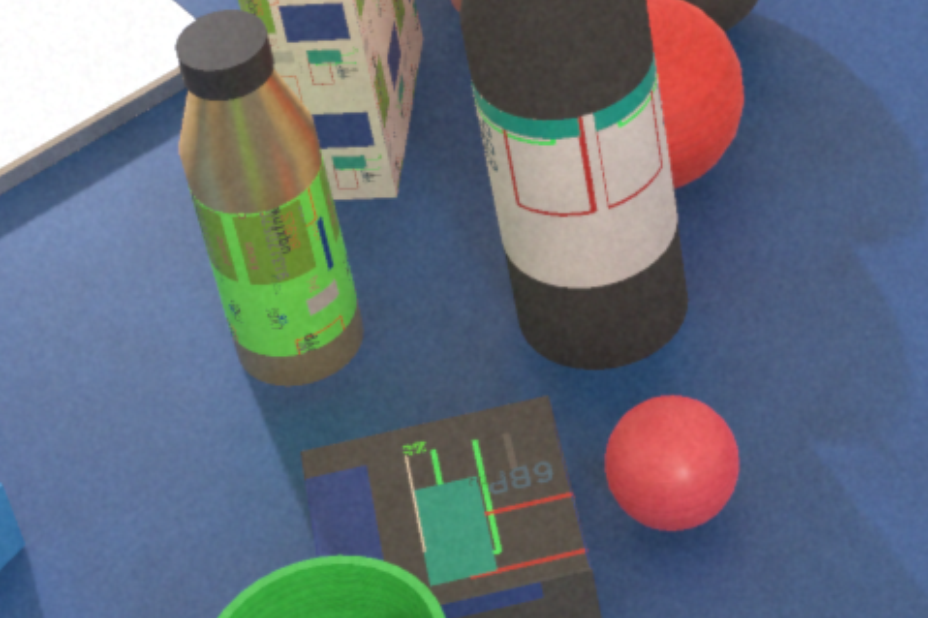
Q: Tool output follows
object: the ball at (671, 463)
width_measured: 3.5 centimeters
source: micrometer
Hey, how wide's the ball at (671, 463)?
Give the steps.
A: Physical size = 3.5 cm, as given
So the width is 3.5 cm.
